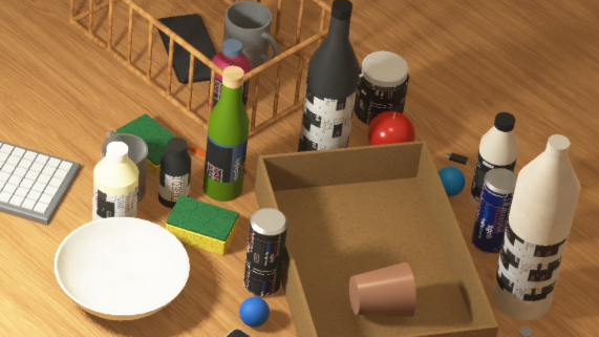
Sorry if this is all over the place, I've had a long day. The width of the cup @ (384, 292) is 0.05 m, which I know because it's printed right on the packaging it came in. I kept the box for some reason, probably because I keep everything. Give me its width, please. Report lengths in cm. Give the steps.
Real span = 5.0 cm (as stated)
There's nothing to calculate: the width is 5.0 cm.
